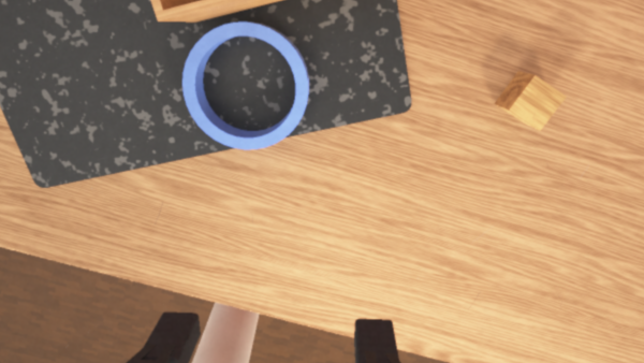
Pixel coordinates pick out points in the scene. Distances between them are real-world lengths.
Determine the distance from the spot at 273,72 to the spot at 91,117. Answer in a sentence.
I'd say 15.5cm.
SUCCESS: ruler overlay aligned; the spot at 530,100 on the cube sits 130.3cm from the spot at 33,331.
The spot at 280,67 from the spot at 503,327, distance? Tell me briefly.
32.6cm
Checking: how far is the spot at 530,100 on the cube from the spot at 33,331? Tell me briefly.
Straight line: 130.3cm.
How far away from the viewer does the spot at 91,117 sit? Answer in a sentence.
The depth is 37.3cm.
